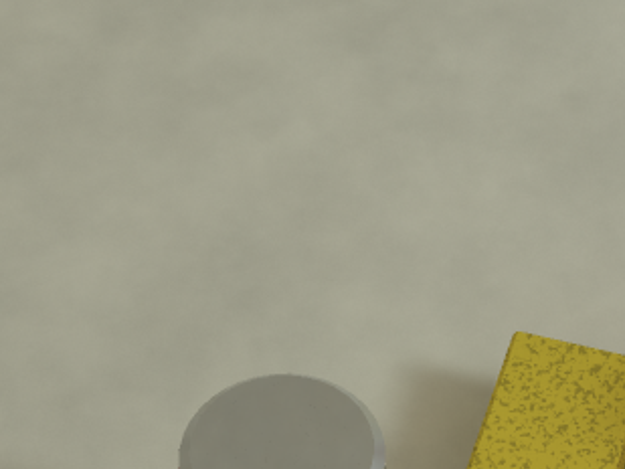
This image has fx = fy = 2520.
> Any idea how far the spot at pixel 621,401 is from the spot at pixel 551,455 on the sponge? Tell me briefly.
Just about 4cm.
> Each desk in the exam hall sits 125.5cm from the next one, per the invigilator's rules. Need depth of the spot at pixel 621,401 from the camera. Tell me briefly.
It's about 99.7cm away.
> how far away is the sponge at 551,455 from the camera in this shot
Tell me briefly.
98cm or so.
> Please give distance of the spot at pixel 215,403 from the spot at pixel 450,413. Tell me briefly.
Roughly 16.1cm.
